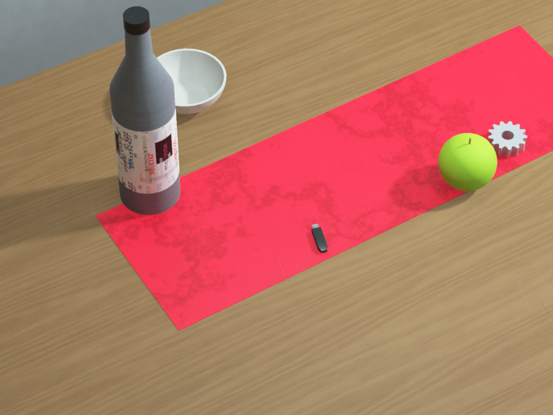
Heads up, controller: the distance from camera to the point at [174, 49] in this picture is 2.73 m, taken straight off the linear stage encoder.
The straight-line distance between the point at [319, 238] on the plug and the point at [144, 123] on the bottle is 0.29 m.
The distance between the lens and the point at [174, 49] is 2.73 m.
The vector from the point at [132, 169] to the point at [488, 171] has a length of 0.48 m.
